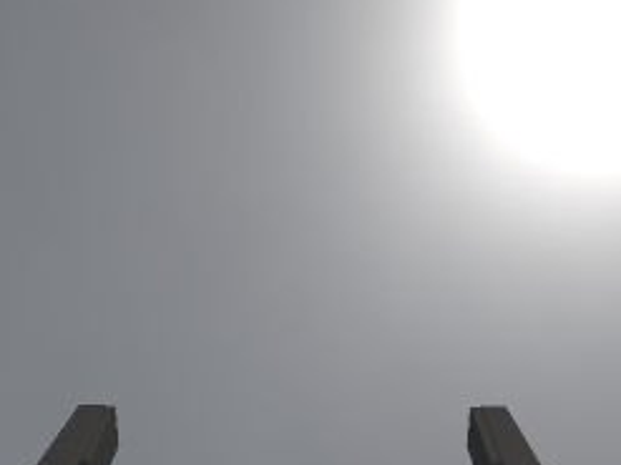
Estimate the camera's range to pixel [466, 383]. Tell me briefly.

Pixel [466, 383] sits about 204 millimetres away.

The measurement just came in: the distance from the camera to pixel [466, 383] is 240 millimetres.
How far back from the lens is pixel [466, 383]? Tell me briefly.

It's 240 millimetres away.

